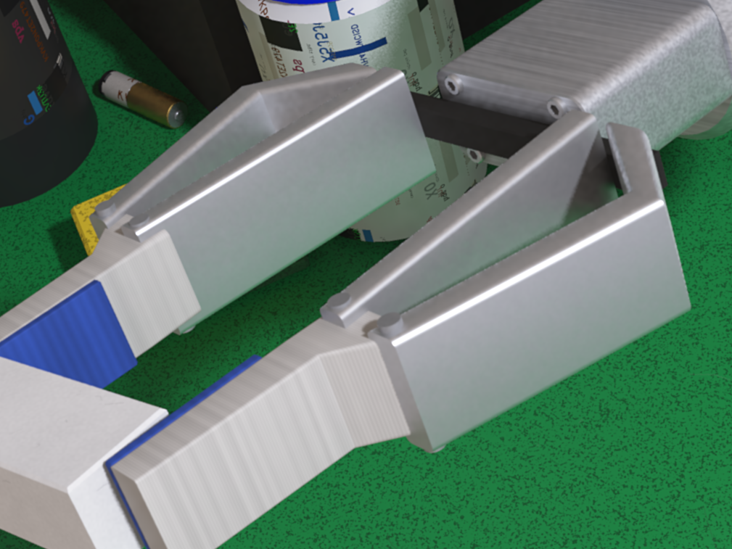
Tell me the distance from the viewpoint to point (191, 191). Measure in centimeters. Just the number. 39
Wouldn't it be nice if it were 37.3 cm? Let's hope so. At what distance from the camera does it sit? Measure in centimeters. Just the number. 39
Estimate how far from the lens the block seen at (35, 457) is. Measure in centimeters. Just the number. 32.5
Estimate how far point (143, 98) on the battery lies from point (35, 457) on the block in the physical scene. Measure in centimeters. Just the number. 55.9
